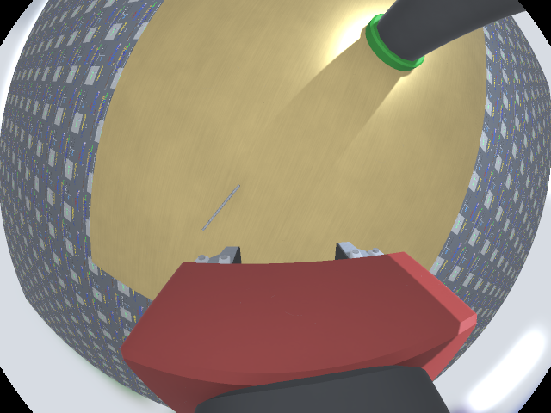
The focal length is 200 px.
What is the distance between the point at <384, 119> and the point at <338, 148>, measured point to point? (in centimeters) 7.5 cm
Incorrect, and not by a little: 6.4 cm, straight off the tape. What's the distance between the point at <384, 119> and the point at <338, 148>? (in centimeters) 6.4 cm
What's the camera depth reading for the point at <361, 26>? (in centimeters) 14.4 cm
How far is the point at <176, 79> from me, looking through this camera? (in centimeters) 16 cm
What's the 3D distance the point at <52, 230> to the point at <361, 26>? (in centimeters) 211.4 cm
